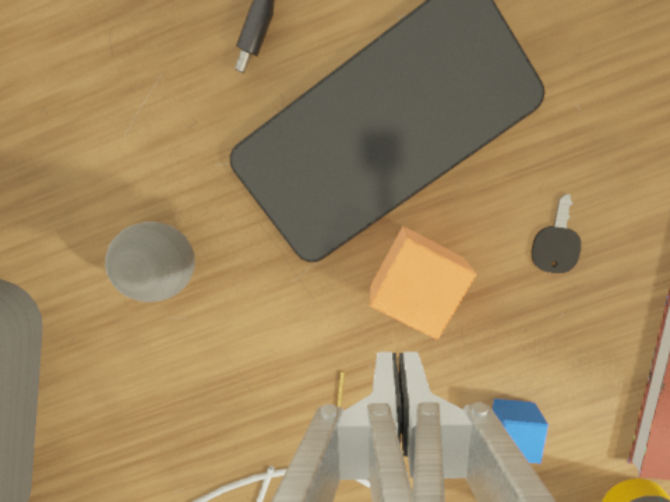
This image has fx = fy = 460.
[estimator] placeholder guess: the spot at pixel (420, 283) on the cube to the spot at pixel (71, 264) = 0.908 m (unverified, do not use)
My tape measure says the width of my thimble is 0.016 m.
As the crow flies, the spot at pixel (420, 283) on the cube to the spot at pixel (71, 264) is 0.204 m.
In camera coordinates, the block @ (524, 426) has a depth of 0.249 m.
